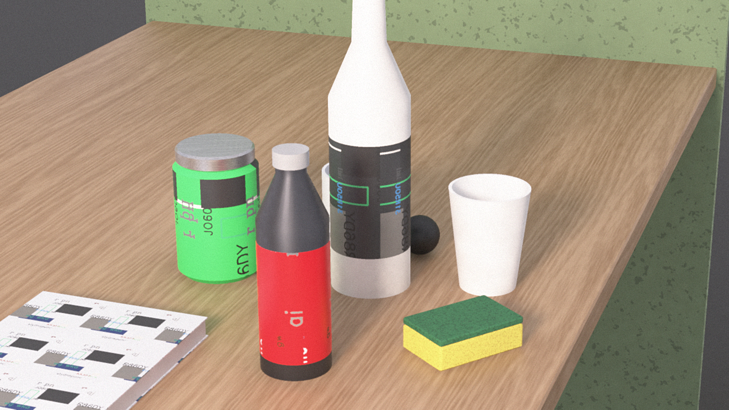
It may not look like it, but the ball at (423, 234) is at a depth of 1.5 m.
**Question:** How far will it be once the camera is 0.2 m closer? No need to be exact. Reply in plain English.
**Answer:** It works out to 1.3 m.

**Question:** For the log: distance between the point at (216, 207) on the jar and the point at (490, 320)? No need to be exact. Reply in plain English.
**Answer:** 0.3 m

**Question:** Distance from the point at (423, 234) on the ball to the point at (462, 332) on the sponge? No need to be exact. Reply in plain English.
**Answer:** 0.2 m

